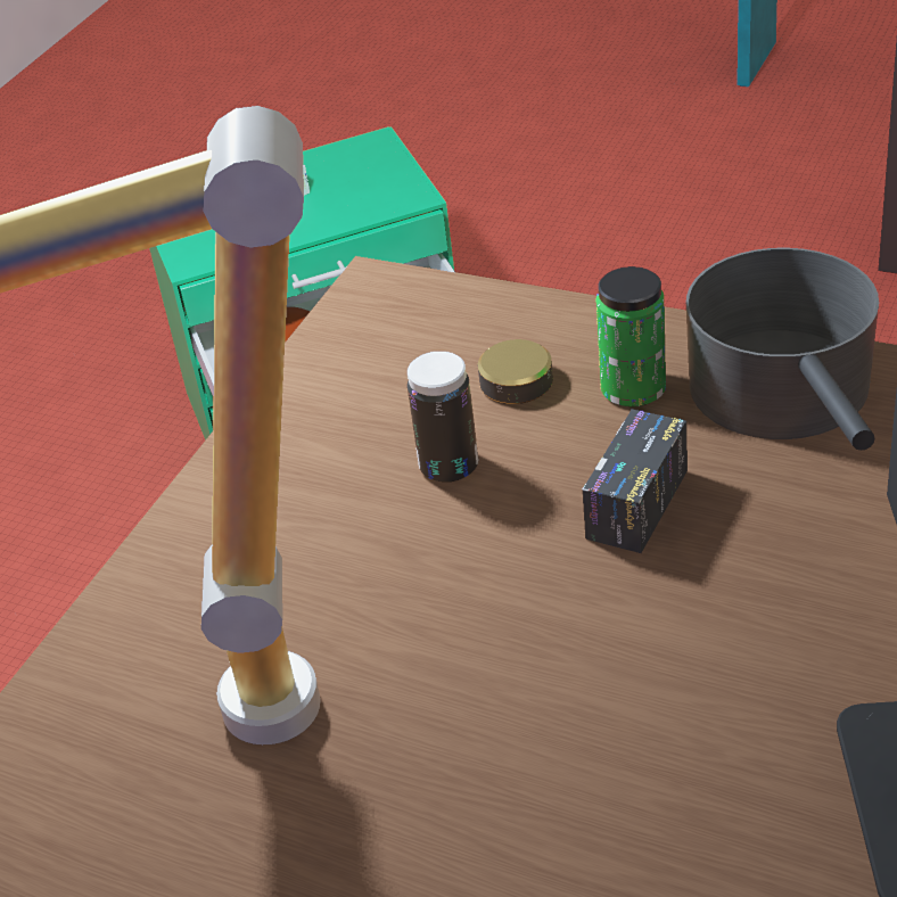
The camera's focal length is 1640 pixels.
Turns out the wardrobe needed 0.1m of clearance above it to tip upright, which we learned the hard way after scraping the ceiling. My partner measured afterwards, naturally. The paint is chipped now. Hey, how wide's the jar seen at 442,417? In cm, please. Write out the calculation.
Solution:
Depth ~ 174.8 cm
Edges: (412, 420), (473, 413)
Apparent size = sqrt((473 - 412)**2 + (420 - 413)**2) = 61 px
Real size = depth * apparent size / focal length = 174.8 * 61 / 1640 = 6.5 cm
